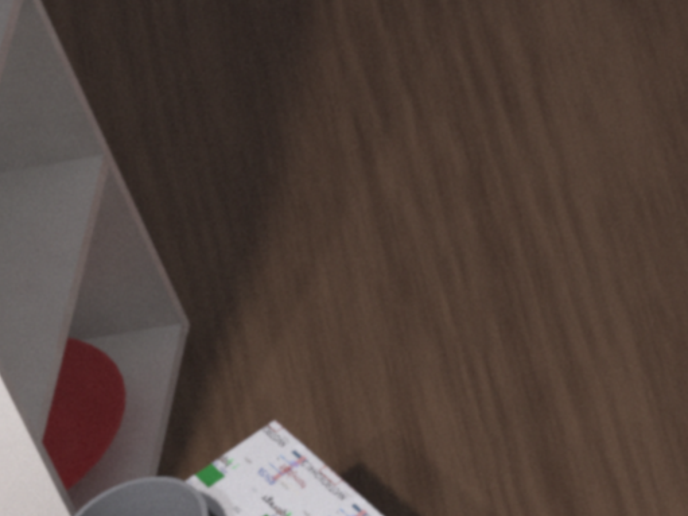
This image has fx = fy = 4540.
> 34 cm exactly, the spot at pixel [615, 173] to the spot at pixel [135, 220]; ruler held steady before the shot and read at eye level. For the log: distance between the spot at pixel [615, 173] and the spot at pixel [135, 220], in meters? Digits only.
0.34
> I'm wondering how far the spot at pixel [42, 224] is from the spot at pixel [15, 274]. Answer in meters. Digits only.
0.05
